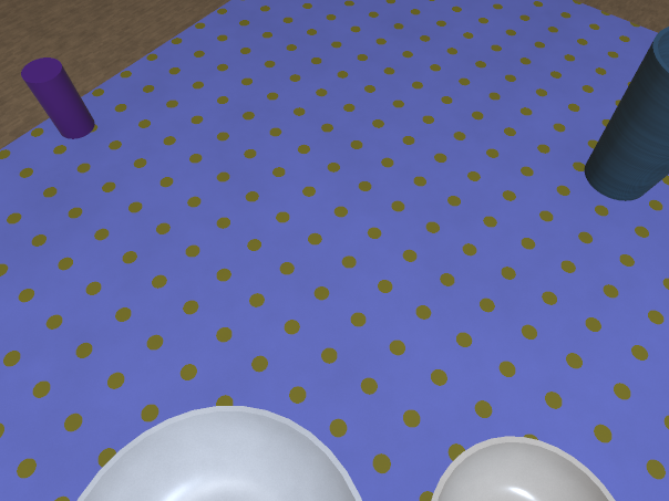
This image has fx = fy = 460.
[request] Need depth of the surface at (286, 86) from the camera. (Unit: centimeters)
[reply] 43.3 cm
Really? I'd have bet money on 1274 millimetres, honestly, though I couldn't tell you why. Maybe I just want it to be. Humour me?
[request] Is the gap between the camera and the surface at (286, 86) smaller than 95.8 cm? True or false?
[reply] true
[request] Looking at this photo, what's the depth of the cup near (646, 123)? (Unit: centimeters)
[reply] 30.7 cm
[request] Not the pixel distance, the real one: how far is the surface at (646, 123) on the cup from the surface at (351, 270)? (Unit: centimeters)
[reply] 22 cm
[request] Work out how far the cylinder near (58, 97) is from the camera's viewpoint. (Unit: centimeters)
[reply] 36.1 cm
